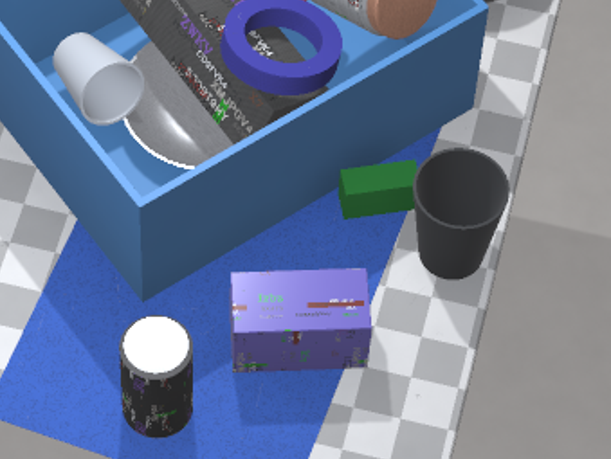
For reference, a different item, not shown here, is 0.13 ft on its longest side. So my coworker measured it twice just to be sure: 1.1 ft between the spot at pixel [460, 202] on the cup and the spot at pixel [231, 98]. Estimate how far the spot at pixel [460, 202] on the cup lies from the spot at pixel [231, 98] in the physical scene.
1.1 ft

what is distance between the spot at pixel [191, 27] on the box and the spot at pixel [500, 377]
4.6 ft

